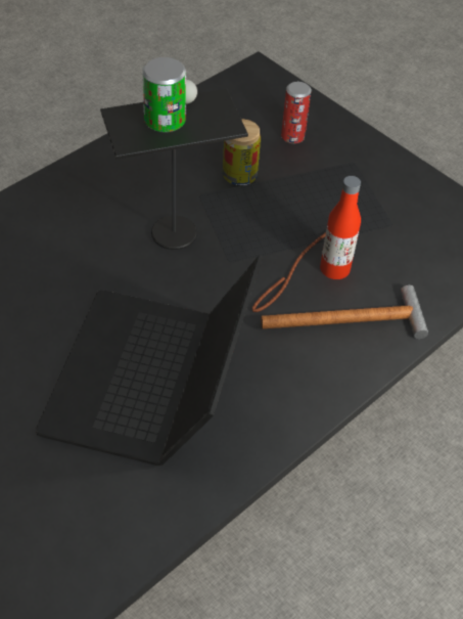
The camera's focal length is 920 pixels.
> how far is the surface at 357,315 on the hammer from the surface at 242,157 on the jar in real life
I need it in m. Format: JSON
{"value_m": 0.42}
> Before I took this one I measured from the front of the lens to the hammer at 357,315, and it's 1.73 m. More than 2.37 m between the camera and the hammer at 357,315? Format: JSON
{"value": false}
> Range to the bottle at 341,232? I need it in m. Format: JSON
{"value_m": 1.72}
